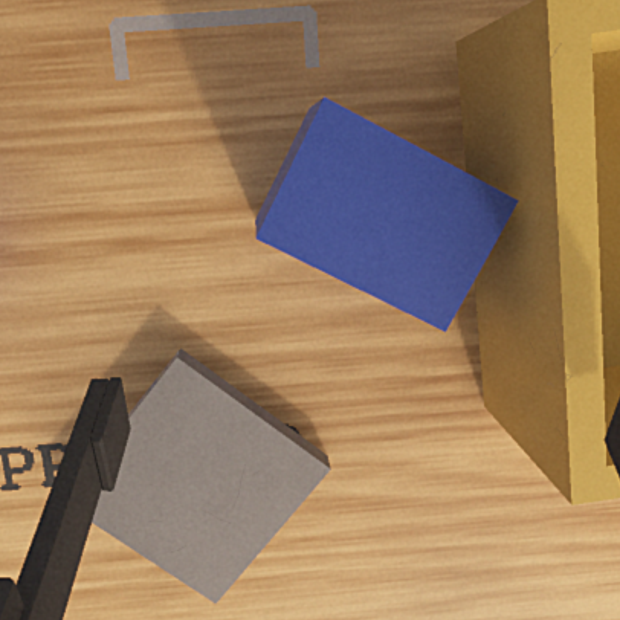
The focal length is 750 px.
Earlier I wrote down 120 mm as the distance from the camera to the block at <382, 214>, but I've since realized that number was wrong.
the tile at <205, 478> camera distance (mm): 178
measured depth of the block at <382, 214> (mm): 139
